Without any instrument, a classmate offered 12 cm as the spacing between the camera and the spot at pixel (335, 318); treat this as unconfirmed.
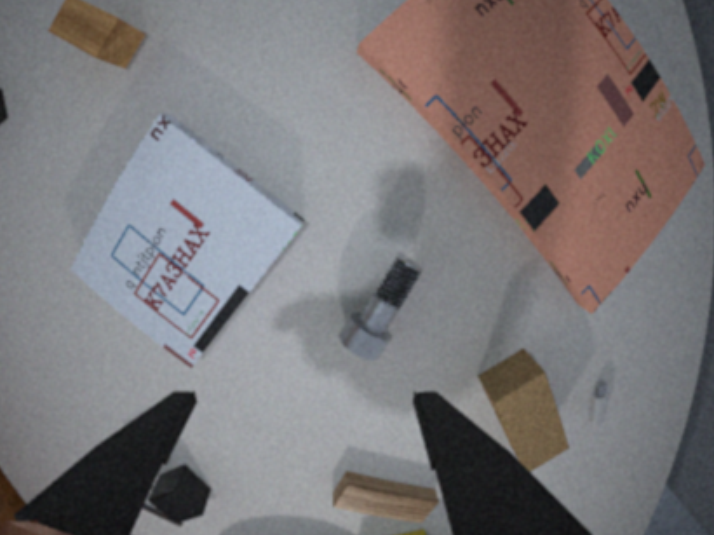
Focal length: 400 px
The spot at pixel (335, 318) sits 27 cm from the camera.
